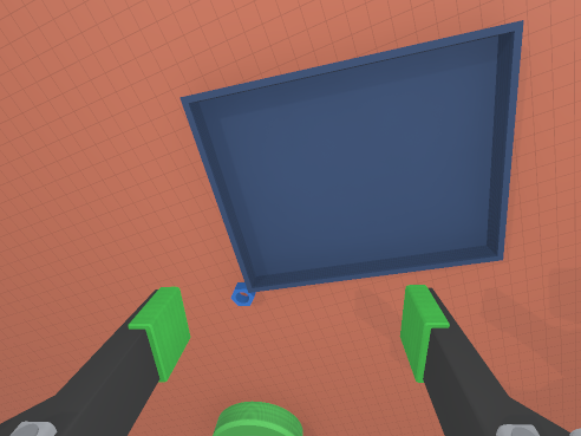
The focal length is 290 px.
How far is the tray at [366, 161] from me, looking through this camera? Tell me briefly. I'd say 6.8 inches.
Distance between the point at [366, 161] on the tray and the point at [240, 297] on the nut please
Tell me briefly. I'd say 5.5 inches.
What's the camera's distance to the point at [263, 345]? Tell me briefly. It's roughly 10 inches from the lens.
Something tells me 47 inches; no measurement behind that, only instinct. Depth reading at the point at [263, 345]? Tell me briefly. About 10 inches from the camera.
